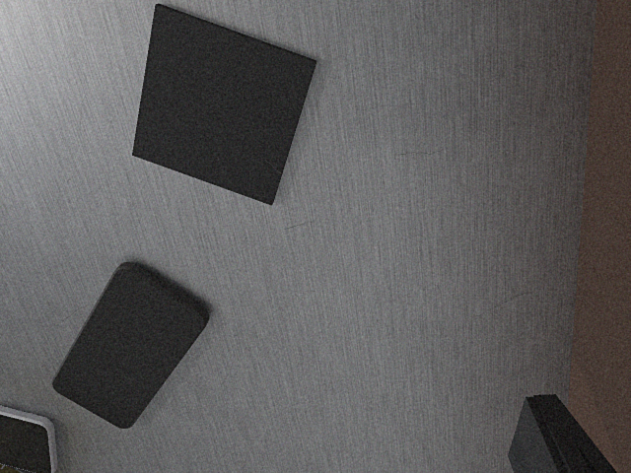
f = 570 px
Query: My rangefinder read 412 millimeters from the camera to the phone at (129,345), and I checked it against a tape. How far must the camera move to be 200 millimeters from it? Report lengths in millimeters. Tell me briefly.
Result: That would be 212 millimeters.
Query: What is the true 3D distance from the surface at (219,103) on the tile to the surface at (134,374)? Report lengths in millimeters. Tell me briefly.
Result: 223 millimeters
